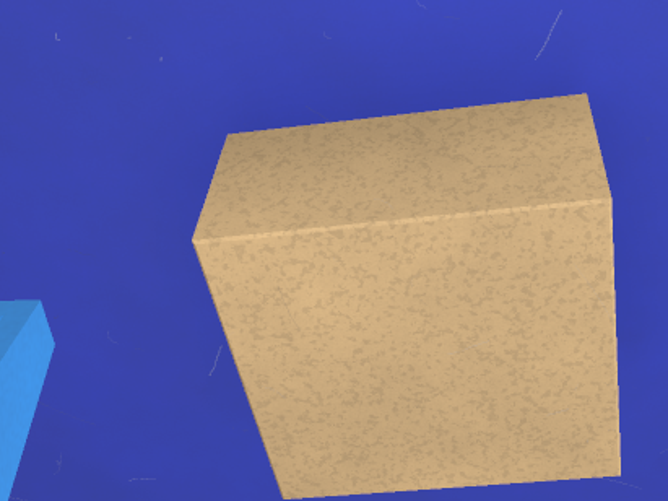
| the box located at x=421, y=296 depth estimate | 25.4 centimetres. |
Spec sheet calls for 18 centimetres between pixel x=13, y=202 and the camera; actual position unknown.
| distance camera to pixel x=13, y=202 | 31.3 centimetres. |
